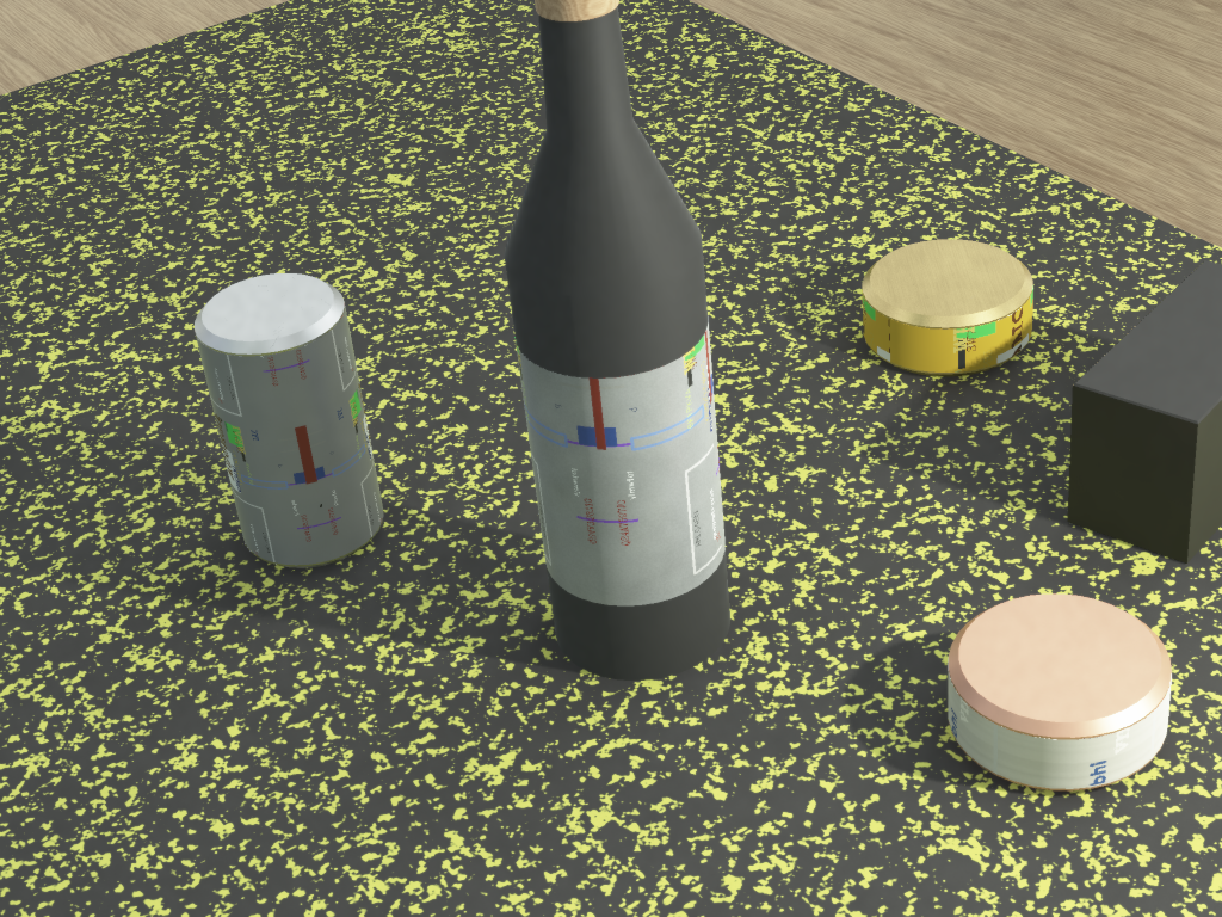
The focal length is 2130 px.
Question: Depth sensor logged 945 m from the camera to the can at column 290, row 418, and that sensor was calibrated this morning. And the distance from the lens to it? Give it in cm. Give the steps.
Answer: 945 m can't be right, so I'll go by the picture.
Real span ≈ 6.4 cm
Edges: (220, 435), (363, 406)
Apparent span = √((363 − 220)² + (435 − 406)²) = 146 px
Distance = focal length × real span ÷ apparent span = 2130 × 6.4 ÷ 146 = 93.4 cm
